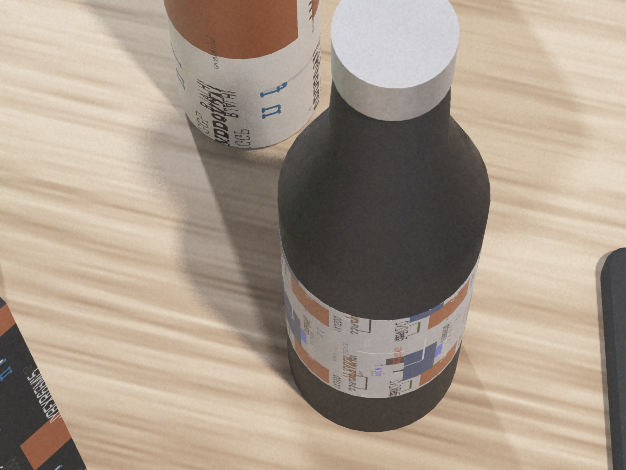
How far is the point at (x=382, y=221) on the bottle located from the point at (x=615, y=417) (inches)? Approx. 6.9 in.
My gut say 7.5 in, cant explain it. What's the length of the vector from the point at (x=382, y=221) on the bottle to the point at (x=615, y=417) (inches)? Approx. 6.9 in.
